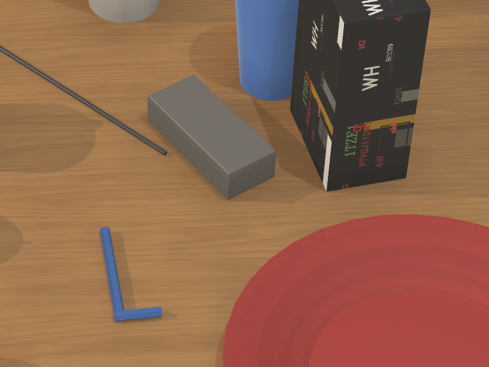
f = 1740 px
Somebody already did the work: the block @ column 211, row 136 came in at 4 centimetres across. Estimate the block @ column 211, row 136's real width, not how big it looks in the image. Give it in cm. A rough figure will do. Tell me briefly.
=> In reality, the block @ column 211, row 136 is 4 centimetres wide.
